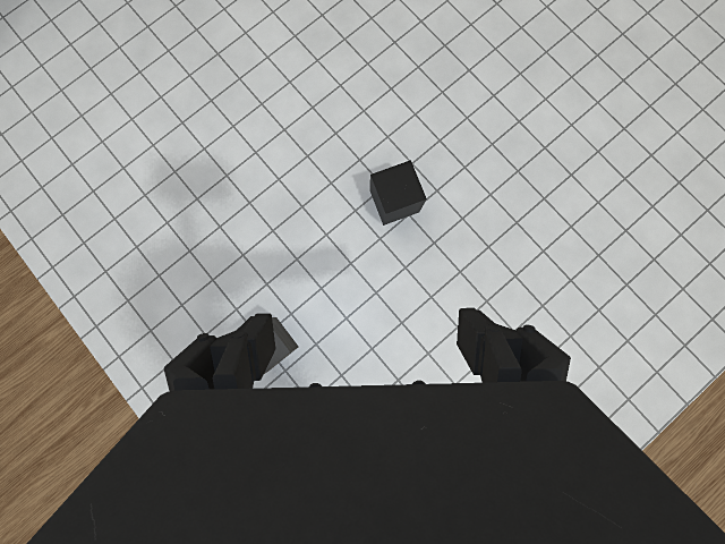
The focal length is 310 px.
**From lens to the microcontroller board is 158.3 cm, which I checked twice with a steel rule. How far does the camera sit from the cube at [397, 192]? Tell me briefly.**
Depth: 30.8 cm.

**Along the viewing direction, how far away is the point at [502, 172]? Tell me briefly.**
About 35.4 cm from the camera.

